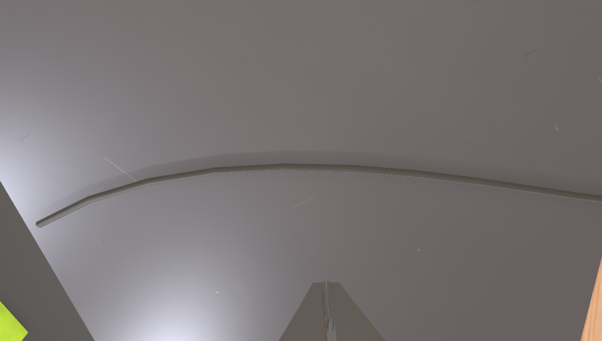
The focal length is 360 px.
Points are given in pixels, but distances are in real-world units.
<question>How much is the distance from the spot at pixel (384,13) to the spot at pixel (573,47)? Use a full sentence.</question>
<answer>The direct distance between the spot at pixel (384,13) and the spot at pixel (573,47) works out to 8.6 cm.</answer>
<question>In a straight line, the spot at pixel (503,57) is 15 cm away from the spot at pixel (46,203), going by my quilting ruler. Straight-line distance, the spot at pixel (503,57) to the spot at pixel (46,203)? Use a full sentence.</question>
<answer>The straight-line distance between the spot at pixel (503,57) and the spot at pixel (46,203) is 15 cm.</answer>
